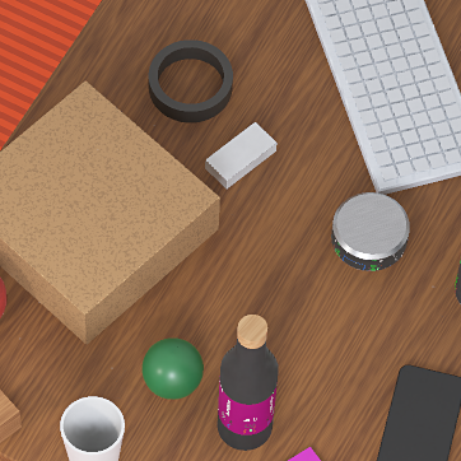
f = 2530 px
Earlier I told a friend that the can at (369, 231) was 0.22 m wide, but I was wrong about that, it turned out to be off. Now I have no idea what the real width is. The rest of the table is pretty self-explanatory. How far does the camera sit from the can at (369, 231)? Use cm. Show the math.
True span ≈ 8.3 cm
Opposite edges: (332, 224), (406, 238)
Apparent span = √((406 − 332)² + (238 − 224)²) = 75 px
Depth = focal length × true span ÷ apparent span = 2530 × 8.3 ÷ 75 = 280.0 cm
